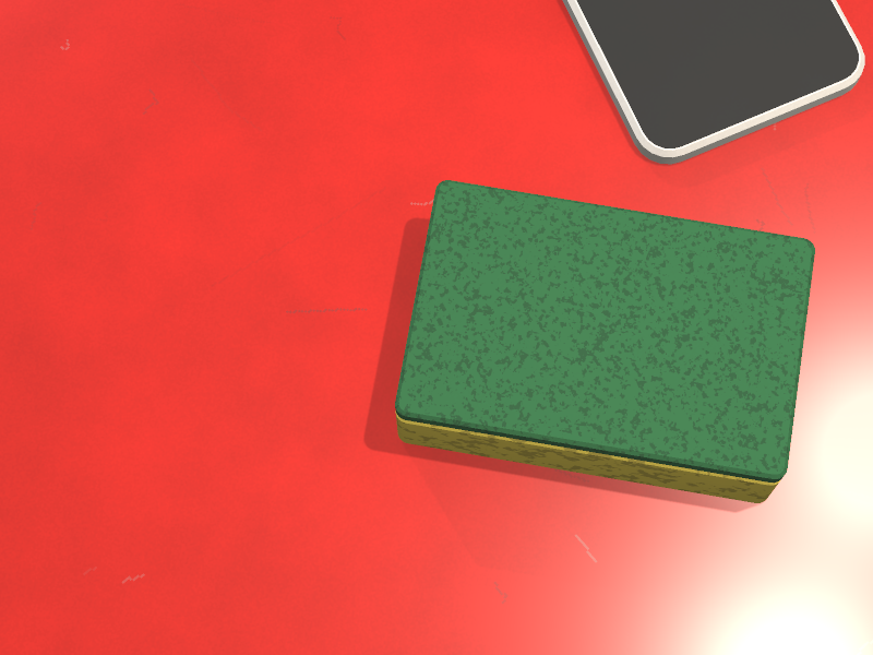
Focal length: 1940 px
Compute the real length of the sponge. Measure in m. approx. 0.101 m
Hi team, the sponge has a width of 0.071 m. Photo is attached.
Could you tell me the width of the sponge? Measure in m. 0.071 m
